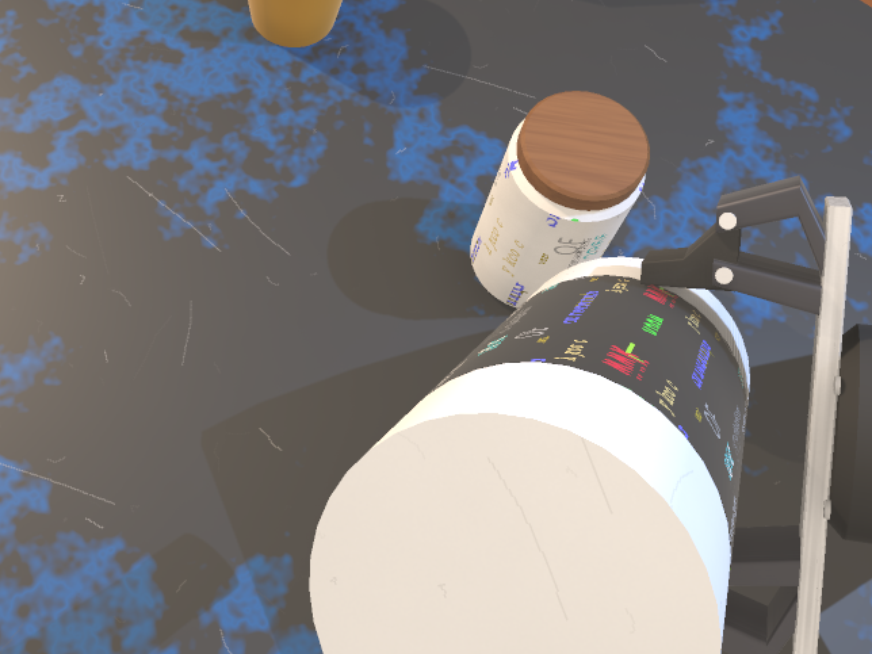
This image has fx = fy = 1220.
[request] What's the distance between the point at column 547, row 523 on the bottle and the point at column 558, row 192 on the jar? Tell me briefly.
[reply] Roughly 446 mm in a straight line.
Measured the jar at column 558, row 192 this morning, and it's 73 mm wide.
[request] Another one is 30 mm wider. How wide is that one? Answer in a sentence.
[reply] Going by the figure you gave, it's 103 mm.
